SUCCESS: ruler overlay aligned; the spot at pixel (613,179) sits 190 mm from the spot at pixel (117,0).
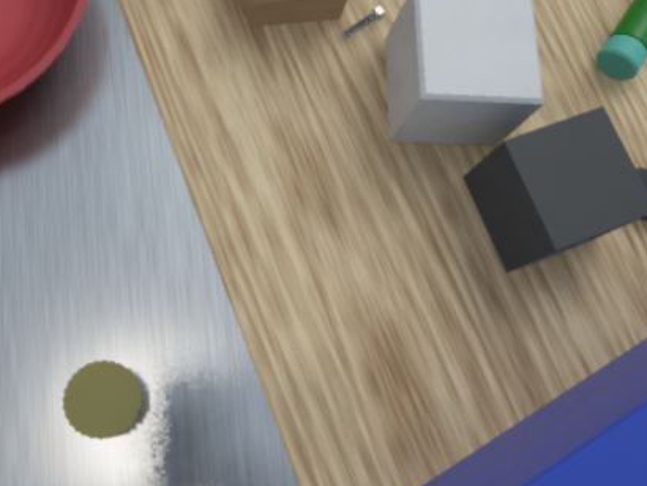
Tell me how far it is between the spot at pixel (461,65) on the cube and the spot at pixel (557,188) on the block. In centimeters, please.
5.1

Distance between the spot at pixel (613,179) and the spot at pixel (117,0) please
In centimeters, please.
19

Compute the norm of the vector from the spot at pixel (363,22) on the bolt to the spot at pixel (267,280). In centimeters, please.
10.8

